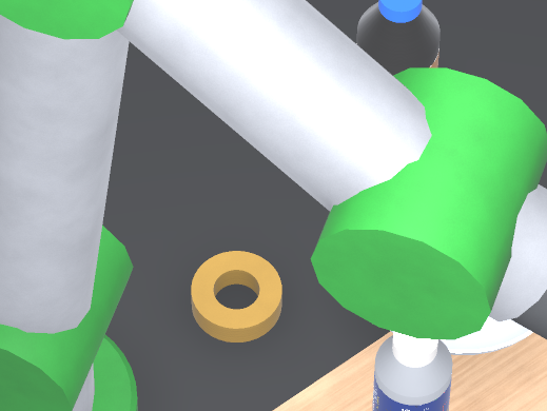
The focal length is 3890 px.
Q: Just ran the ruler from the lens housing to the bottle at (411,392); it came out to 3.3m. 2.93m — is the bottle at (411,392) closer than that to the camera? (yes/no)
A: no
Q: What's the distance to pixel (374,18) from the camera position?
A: about 3.44m
